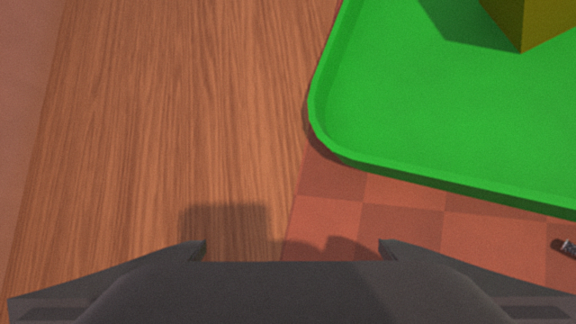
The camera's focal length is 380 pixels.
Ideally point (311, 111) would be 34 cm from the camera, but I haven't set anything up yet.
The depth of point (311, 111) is 24 cm.
